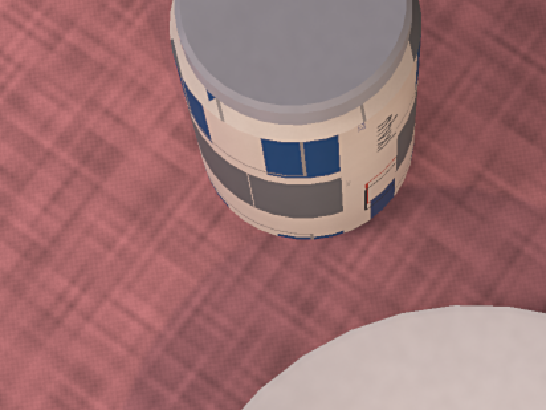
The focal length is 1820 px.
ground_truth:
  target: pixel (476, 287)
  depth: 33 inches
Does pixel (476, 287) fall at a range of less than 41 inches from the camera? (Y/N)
Y
